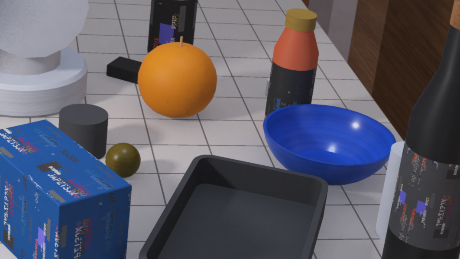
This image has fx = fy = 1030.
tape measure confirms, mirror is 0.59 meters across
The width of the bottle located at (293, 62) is 0.04 meters.
